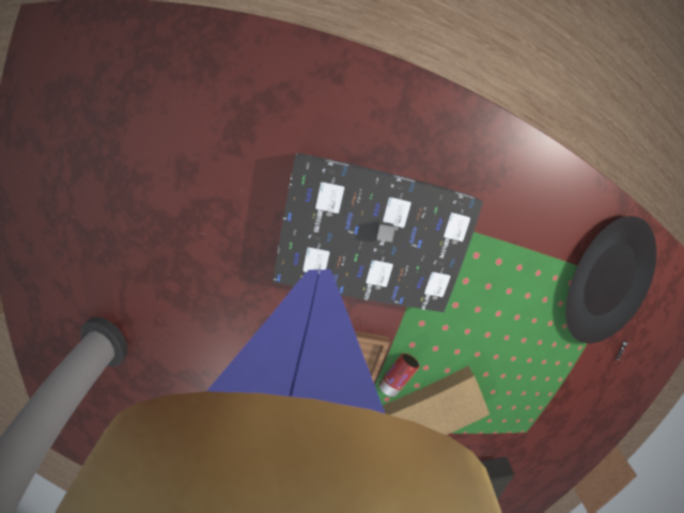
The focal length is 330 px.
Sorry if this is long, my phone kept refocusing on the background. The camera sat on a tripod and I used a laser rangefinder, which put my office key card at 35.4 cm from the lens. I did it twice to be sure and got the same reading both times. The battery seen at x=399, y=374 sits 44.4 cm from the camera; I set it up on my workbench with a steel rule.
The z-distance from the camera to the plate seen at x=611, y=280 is 43.8 cm.
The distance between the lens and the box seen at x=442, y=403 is 47.6 cm.
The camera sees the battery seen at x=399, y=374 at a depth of 44.4 cm.
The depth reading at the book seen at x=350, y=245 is 36.6 cm.
